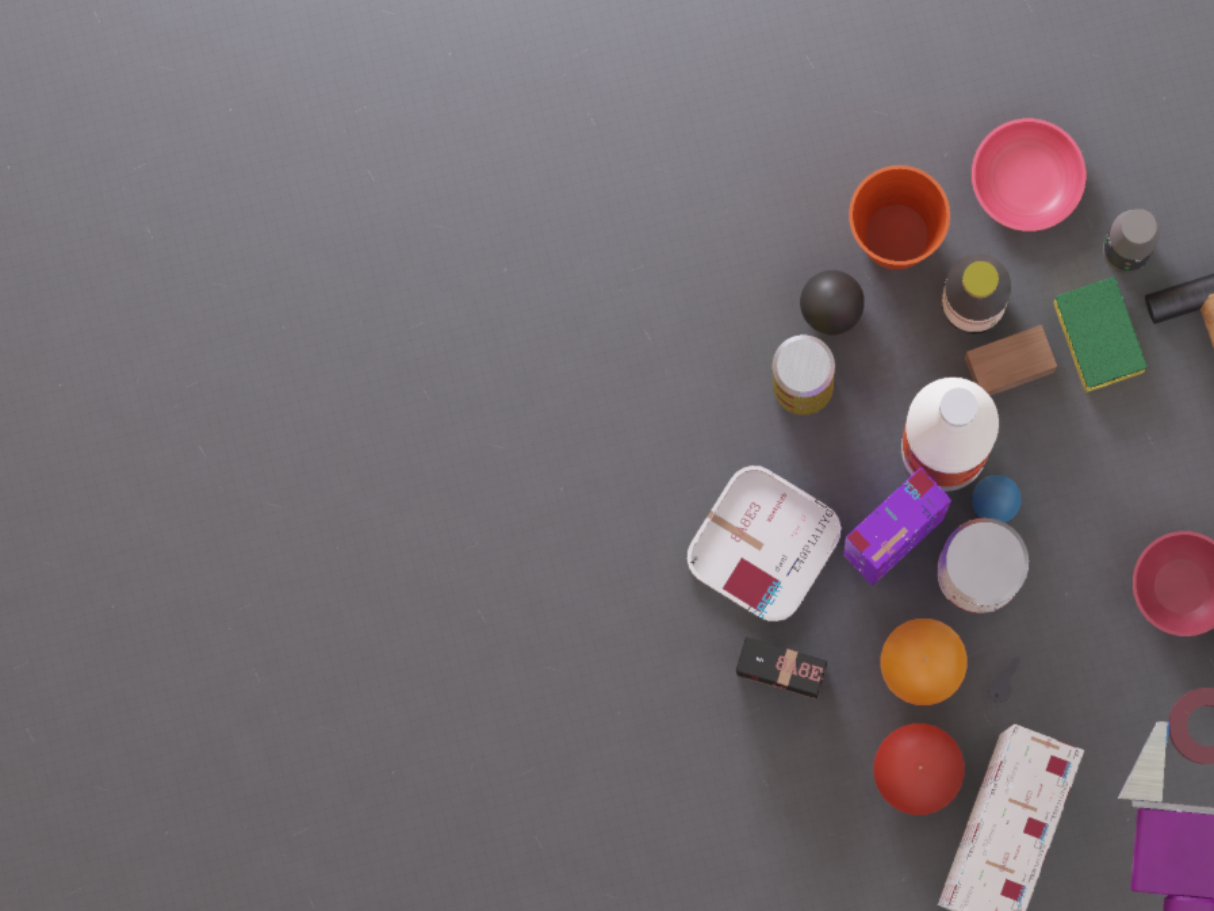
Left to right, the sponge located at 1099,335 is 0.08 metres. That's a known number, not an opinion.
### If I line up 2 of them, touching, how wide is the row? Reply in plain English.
That comes to 0.16 metres.

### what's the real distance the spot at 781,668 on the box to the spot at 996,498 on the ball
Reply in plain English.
It comes to 0.33 metres.

